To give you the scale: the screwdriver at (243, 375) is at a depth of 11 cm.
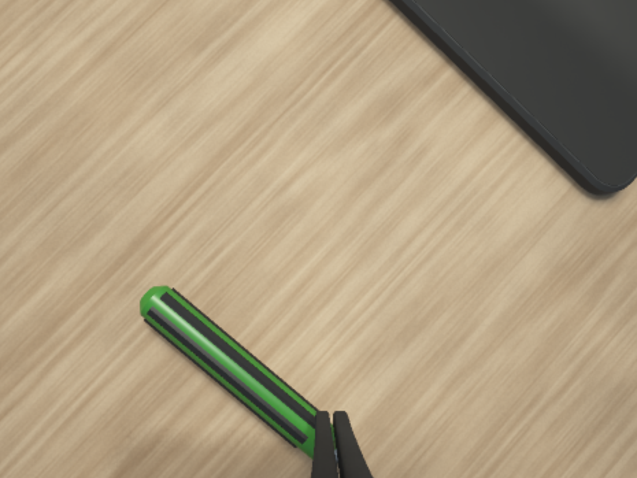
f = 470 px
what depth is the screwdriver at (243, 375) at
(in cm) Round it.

The depth is 11 cm.

